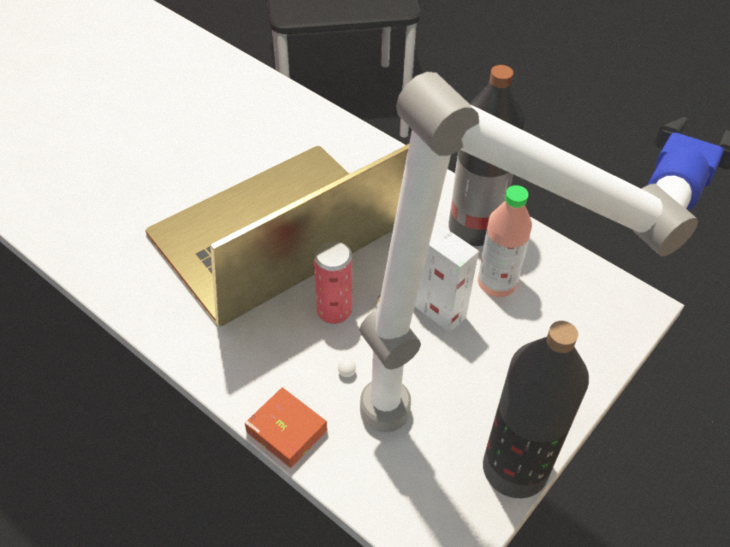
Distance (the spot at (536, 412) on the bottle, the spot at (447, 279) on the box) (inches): 11.7
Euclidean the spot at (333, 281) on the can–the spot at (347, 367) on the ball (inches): 4.8
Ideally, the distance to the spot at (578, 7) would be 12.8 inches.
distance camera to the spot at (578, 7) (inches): 126.3
